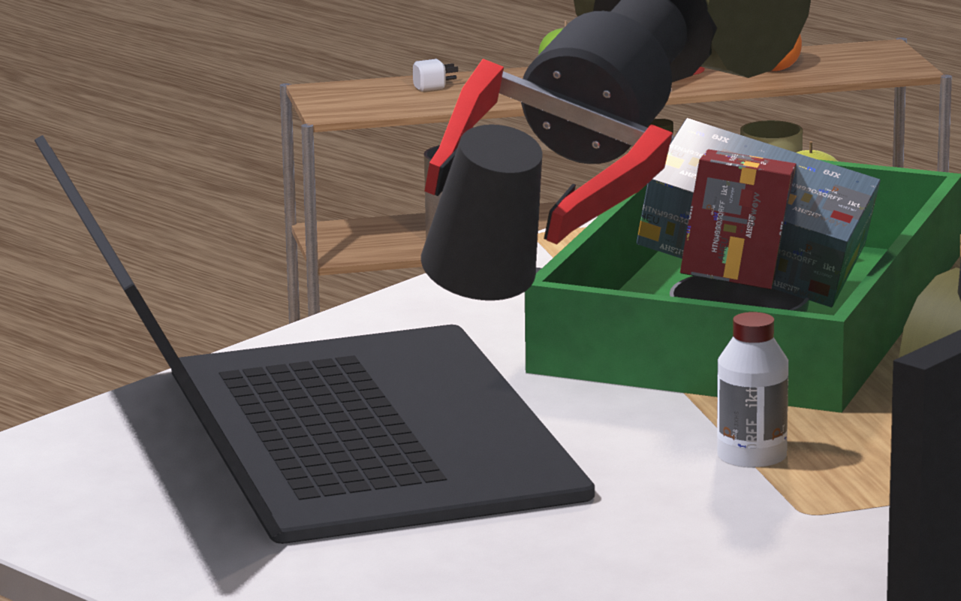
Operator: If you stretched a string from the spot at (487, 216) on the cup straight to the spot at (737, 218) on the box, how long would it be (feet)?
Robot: 2.4 ft
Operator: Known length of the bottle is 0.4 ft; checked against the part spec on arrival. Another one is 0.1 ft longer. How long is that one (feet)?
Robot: 0.5 ft
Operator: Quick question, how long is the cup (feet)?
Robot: 0.4 ft
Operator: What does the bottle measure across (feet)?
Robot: 0.2 ft
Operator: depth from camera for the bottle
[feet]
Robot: 8.7 ft
